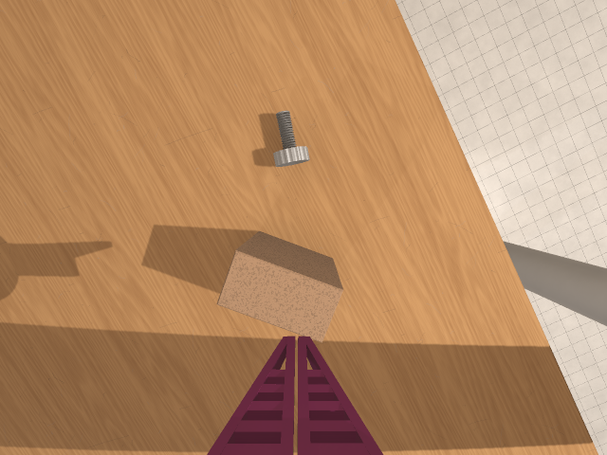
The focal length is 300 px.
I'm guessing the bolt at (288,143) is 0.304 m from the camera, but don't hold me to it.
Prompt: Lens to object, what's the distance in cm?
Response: 24.4 cm

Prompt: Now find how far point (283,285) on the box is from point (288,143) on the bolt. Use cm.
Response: 11.9 cm

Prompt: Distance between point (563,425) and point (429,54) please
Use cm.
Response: 85.9 cm

